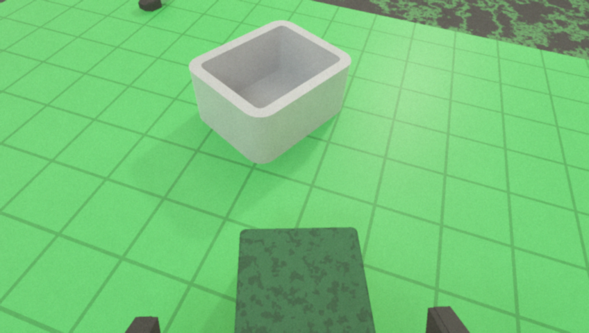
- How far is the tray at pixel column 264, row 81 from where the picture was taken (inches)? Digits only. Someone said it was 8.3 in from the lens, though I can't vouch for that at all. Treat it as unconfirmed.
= 10.9
